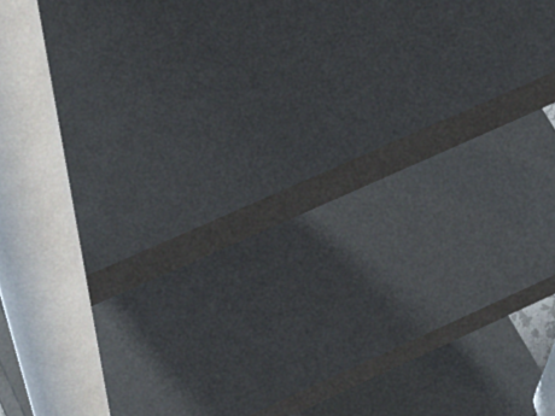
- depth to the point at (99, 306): 23.7 inches
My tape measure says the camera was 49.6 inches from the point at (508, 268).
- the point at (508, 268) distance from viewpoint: 49.6 inches
